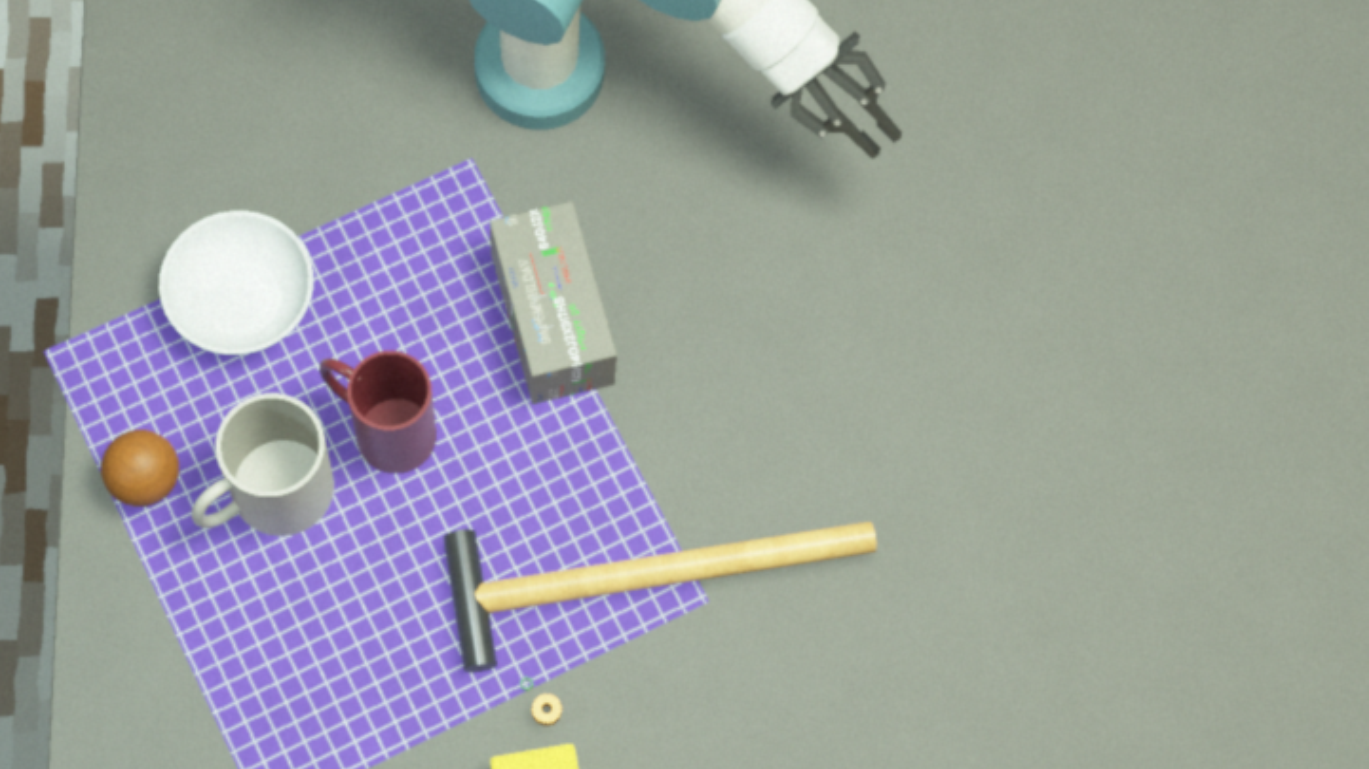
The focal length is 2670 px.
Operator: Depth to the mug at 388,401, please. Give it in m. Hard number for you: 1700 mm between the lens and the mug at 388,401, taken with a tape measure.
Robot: 1.7
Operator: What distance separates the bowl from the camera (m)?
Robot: 1.73
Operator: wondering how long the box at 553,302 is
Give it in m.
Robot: 0.12
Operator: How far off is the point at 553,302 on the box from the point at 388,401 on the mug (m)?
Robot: 0.13
